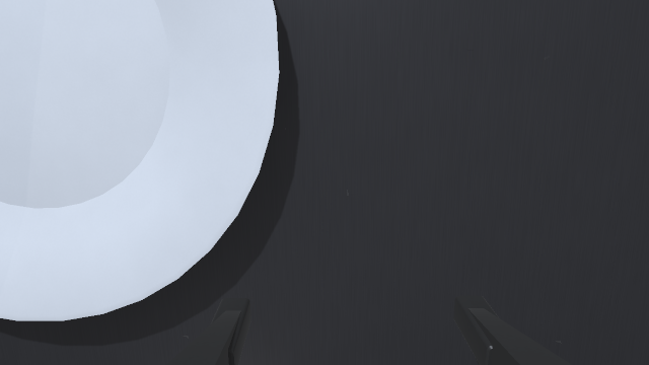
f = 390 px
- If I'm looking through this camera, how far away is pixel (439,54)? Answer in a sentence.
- The depth of pixel (439,54) is 0.178 metres.
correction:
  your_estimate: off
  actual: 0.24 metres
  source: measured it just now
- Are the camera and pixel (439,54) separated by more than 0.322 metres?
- No
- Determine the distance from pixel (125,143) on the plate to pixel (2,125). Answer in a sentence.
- Taking depth into account, pixel (125,143) on the plate and pixel (2,125) are 0.083 metres apart.
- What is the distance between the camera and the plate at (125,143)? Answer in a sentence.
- The range from the camera to the plate at (125,143) is 0.256 metres.
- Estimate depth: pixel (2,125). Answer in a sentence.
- The camera sees pixel (2,125) at a depth of 0.258 metres.
